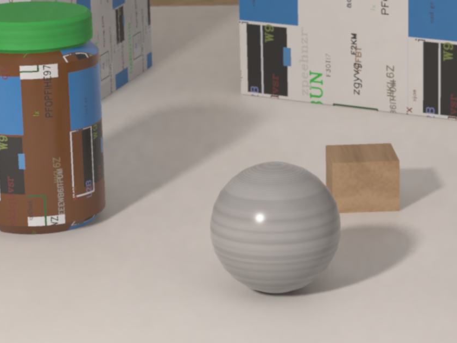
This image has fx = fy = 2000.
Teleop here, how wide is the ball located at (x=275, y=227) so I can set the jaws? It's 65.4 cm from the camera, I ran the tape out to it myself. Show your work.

Distance = 65.4 cm (given)
Edges: (210, 227), (340, 227)
Apparent span = 340 - 210 = 130 px
Real span = distance * apparent span / focal length = 65.4 * 130 / 2000 = 4.3 cm
